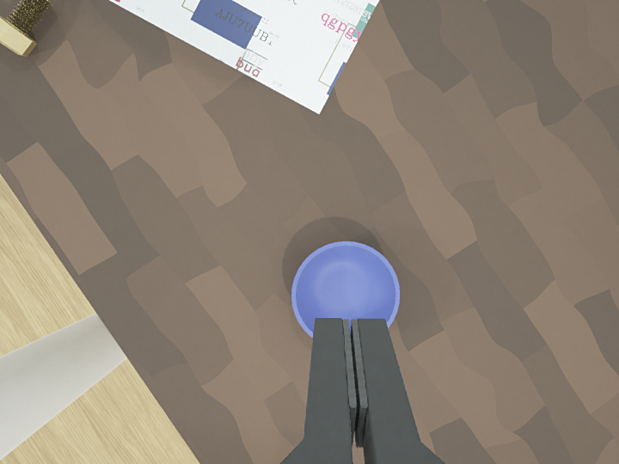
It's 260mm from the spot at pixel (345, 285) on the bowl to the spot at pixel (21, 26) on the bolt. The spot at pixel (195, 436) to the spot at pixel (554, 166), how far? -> 308mm.
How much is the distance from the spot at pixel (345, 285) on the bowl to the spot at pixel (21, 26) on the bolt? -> 260mm.
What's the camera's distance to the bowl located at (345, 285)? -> 239mm.
